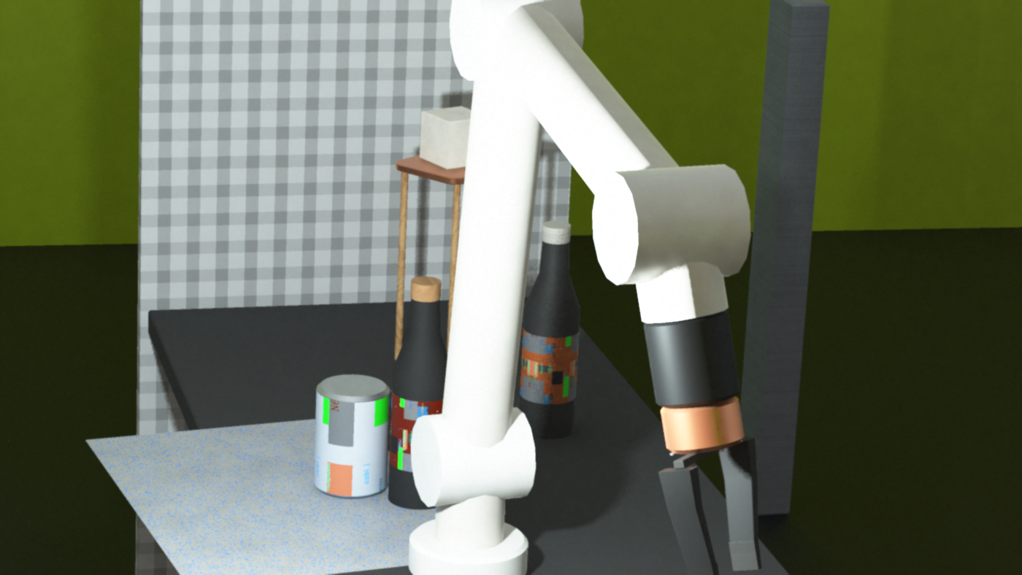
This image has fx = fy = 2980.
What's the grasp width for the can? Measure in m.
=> 0.07
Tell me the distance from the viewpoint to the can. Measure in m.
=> 2.98
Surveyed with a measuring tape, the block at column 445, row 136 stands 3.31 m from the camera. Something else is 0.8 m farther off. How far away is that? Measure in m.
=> 4.11
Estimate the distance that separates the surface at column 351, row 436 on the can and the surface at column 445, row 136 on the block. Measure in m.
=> 0.47
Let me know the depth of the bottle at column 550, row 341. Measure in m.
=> 3.15
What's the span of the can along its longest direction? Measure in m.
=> 0.13
